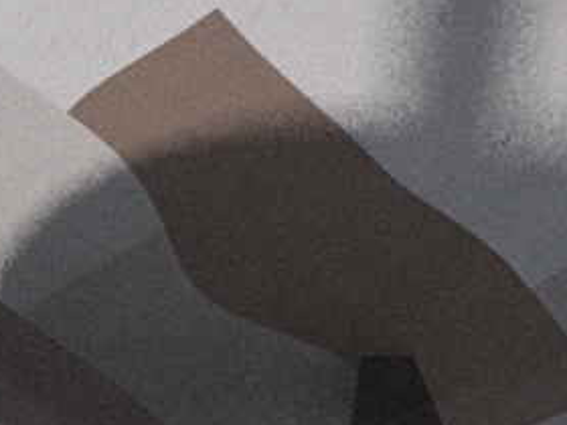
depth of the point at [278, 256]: 11 cm
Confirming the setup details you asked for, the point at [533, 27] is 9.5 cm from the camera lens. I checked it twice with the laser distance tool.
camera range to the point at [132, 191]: 10.1 cm
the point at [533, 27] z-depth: 9.5 cm
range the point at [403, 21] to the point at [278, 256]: 3.8 cm
